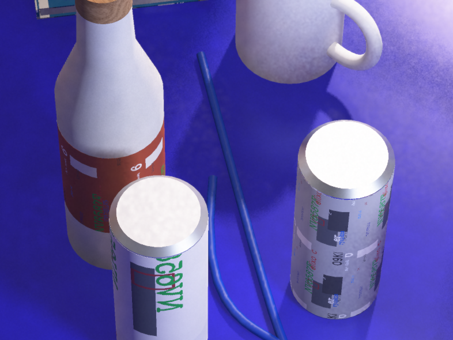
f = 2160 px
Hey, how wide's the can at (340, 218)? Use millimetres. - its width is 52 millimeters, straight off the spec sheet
52
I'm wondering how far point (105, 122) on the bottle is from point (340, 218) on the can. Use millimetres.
138
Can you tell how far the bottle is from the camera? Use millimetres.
1164
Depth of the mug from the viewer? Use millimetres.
1325
